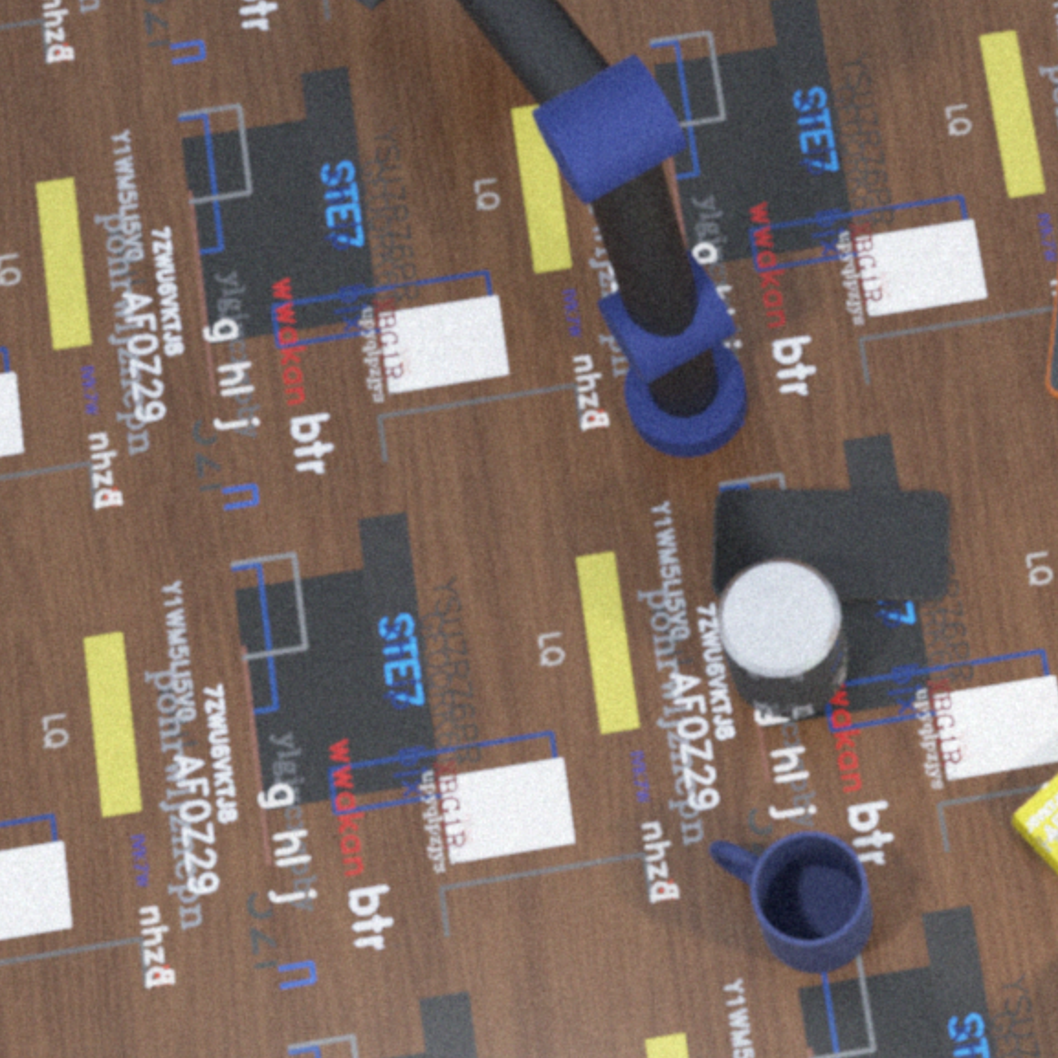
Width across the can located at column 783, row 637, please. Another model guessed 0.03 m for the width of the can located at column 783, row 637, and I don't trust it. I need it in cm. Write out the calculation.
Distance from the camera ~ 233.6 cm
Edge pixels: (725, 652), (843, 623)
Size in pixels = sqrt((843 - 725)**2 + (652 - 623)**2) = 122 px
Focal length ~ 3910 px
Actual size = distance from the camera * size in pixels / focal length = 233.6 * 122 / 3910 = 7.3 cm
